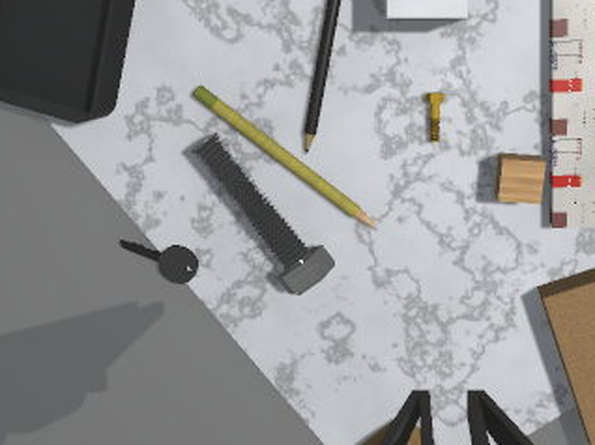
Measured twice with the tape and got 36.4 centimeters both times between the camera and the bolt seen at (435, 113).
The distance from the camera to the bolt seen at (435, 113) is 36.4 centimeters.
